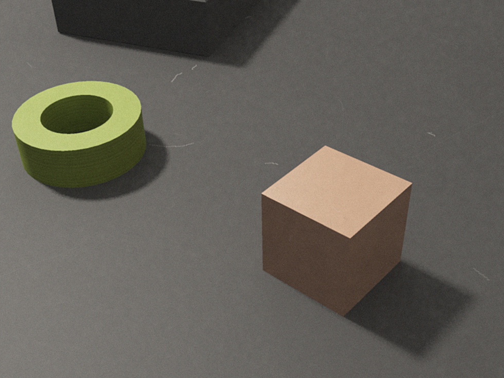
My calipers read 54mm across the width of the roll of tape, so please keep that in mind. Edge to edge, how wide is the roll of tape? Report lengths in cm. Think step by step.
Physical span ≈ 5.4 cm (from the question)
So the width is 5.4 cm.
